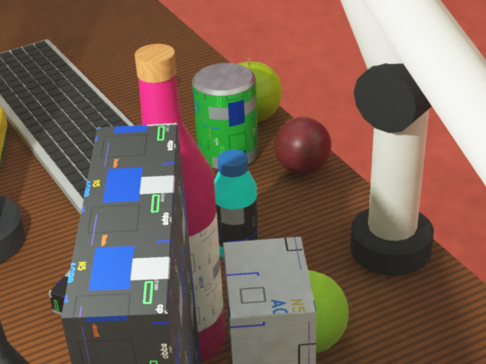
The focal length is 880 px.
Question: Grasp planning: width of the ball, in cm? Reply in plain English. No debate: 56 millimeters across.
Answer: Measured across, the ball comes to 5.6 centimetres.

